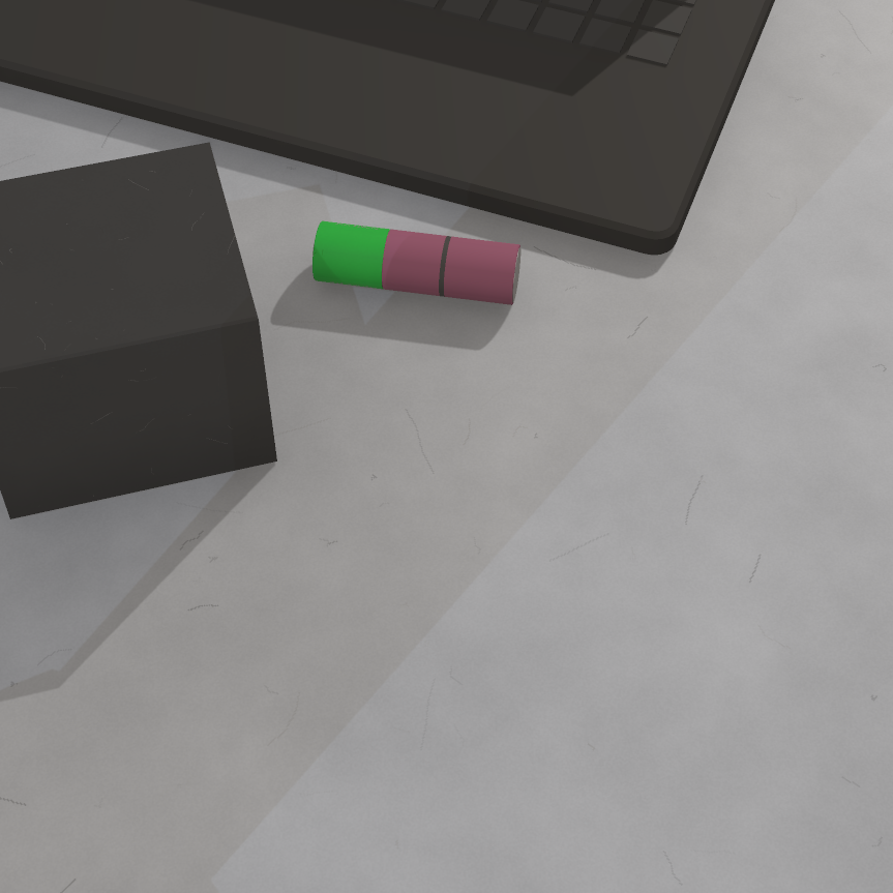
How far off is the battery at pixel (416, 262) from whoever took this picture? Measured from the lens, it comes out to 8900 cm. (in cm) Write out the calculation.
8900 cm can't be right, so I'll go by the picture.
Real size ≈ 2.0 cm
Opposite edges: (412, 291), (419, 233)
Size in pixels = sqrt((419 - 412)^2 + (291 - 233)^2) = 58 px
Focal length ≈ 1760 px
Depth = focal length * real size / size in pixels = 1760 * 2.0 / 58 = 60.7 cm
